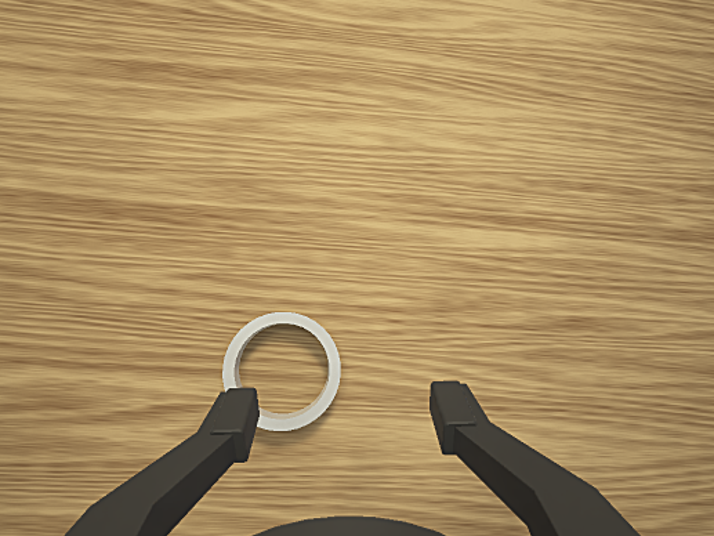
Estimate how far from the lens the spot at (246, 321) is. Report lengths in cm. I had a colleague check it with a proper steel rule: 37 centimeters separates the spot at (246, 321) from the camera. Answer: 37 centimetres.
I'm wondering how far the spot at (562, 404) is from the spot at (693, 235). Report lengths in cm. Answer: 21.4 centimetres.
